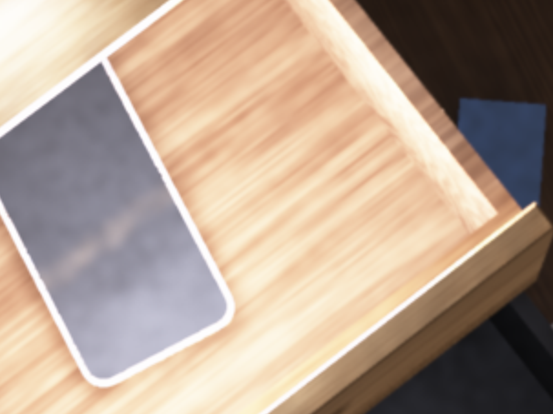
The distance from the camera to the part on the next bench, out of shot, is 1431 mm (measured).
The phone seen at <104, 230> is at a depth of 1103 mm.
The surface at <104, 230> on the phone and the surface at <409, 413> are 220 mm apart.
